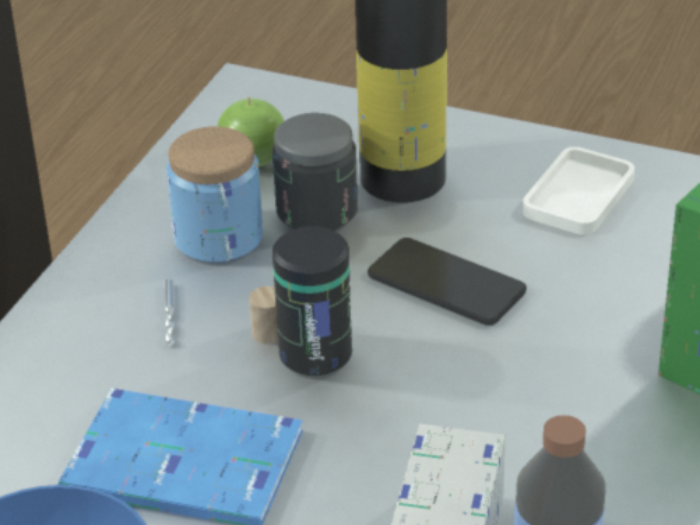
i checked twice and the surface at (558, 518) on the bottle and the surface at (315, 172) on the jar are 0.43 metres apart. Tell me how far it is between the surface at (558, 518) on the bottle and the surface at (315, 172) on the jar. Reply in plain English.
Straight-line distance, the surface at (558, 518) on the bottle to the surface at (315, 172) on the jar: 0.43 metres.
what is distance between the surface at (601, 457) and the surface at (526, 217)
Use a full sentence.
As the crow flies, the surface at (601, 457) to the surface at (526, 217) is 0.27 metres.
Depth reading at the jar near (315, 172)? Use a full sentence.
The camera is separated from the jar near (315, 172) by 1.35 metres.
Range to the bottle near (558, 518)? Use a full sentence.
The distance between the lens and the bottle near (558, 518) is 1 metre.
